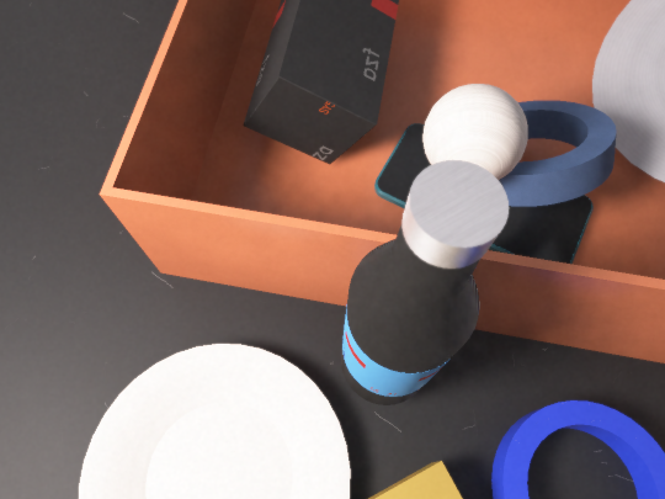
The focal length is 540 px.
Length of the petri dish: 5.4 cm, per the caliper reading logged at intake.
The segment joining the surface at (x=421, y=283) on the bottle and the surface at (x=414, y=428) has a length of 19.9 cm.
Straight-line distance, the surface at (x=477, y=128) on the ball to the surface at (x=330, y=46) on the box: 13.3 cm.
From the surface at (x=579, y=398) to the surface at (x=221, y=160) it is 31.5 cm.
